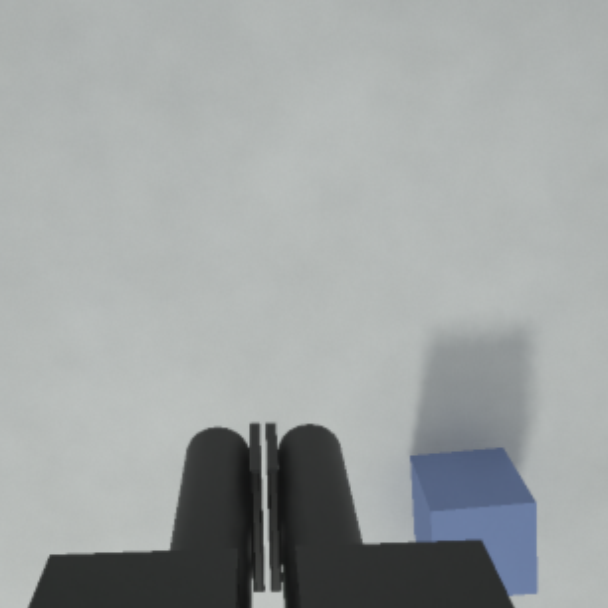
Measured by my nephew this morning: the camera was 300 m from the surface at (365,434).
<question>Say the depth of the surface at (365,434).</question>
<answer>It looks closer to 302 millimetres, so I'd double-check that 300 m.</answer>
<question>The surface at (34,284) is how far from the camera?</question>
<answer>Around 275 millimetres.</answer>
